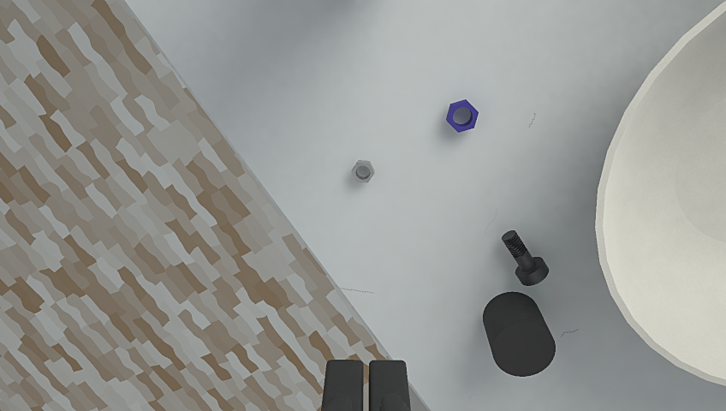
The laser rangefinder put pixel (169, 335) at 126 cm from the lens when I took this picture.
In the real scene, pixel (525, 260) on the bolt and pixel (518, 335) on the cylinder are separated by 4 cm, point to point.
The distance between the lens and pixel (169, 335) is 126 cm.
